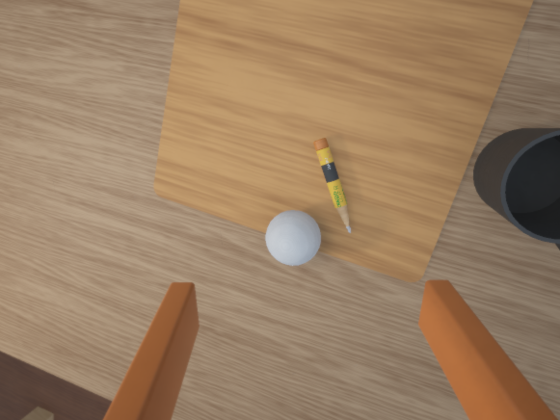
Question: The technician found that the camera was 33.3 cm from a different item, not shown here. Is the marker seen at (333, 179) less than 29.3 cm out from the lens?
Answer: No

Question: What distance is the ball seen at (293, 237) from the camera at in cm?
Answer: Estimated at 33.5 cm.

